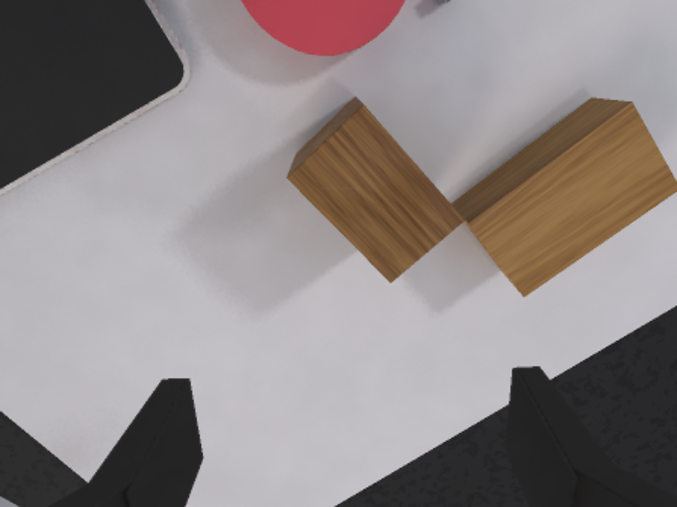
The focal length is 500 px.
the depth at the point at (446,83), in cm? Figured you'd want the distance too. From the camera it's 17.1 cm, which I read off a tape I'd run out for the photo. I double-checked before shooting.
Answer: 17.1
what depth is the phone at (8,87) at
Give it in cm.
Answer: 16.4
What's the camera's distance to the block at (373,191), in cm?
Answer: 13.9
